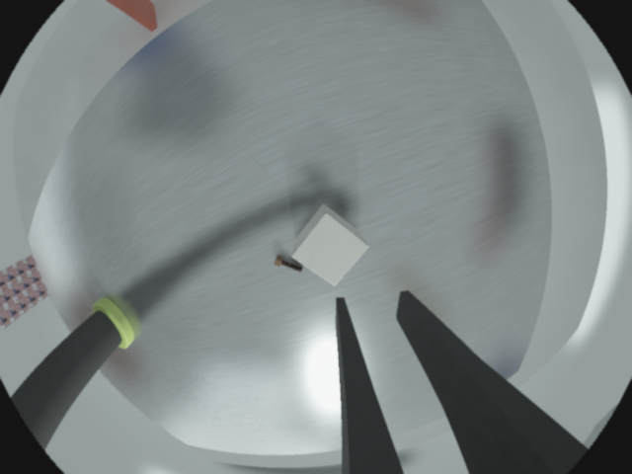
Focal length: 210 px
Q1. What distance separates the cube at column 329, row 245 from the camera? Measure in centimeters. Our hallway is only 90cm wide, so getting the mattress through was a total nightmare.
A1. roughly 14.8cm

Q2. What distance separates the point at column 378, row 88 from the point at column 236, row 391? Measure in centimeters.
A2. roughly 42.4cm

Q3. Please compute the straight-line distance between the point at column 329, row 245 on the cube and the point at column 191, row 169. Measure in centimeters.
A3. roughly 14.3cm

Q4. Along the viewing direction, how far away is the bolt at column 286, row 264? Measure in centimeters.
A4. roughly 18.7cm

